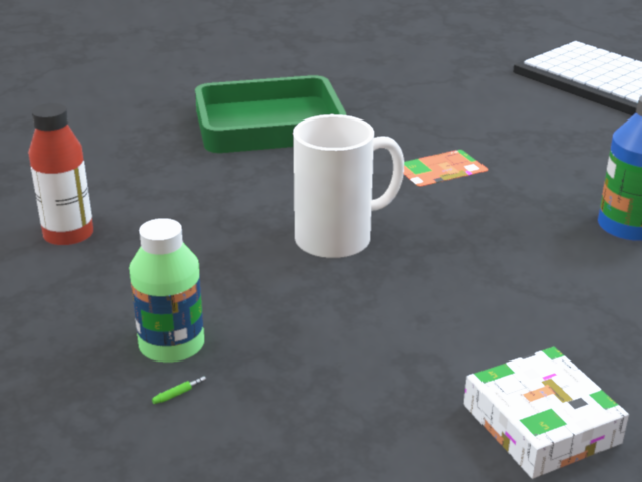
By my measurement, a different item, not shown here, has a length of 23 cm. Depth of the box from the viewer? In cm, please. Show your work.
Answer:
Real size ≈ 8.7 cm
Edges: (504, 363), (588, 455)
Size in the image = √((588 − 504)² + (455 − 363)²) = 125 px
Focal length ≈ 970 px
Depth = focal length × real size / size in the image = 970 × 8.7 / 125 = 67.5 cm
